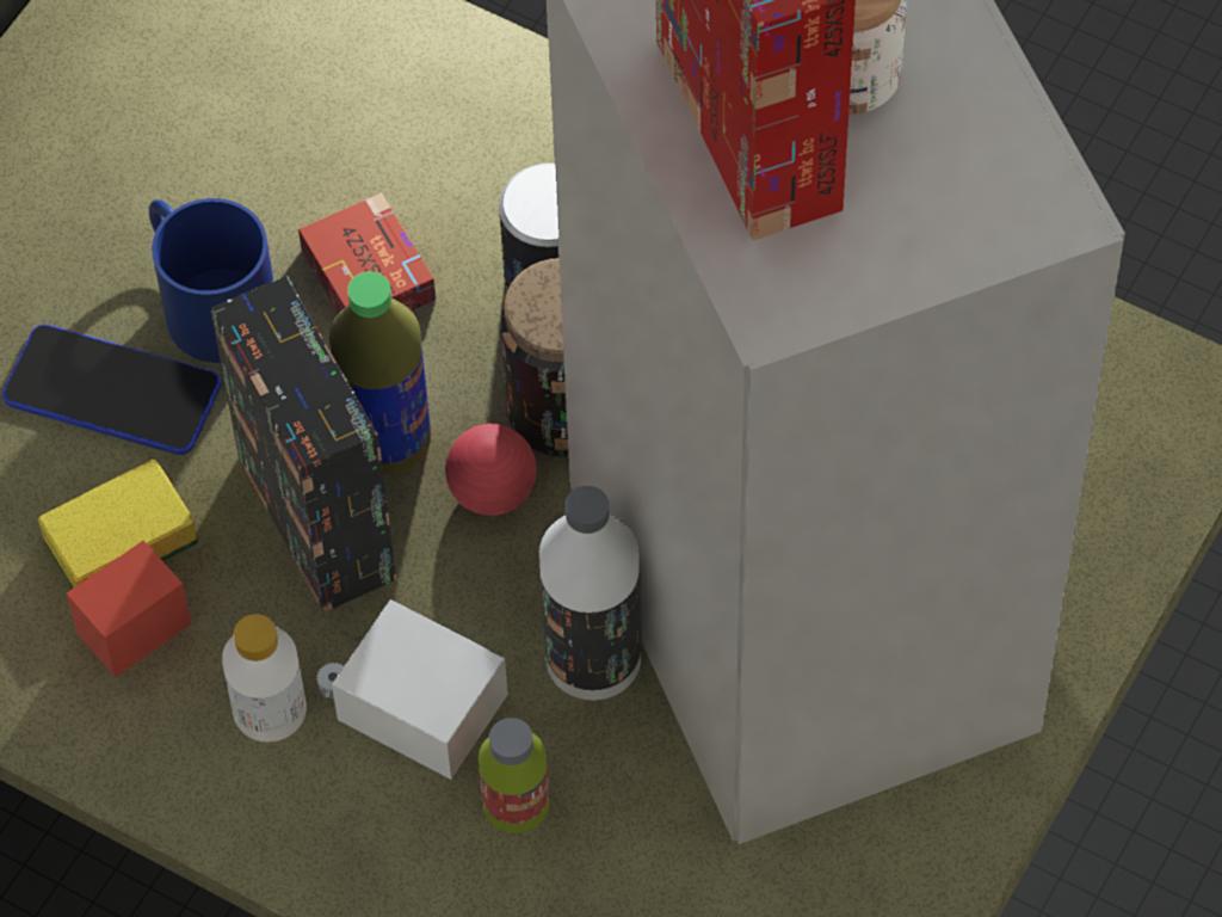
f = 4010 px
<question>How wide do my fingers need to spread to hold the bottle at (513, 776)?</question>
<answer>0.05 meters</answer>
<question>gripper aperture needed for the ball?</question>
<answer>0.06 meters</answer>
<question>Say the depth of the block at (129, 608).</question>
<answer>2.85 meters</answer>
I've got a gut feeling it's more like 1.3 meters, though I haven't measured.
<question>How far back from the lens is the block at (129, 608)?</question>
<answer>2.85 meters</answer>
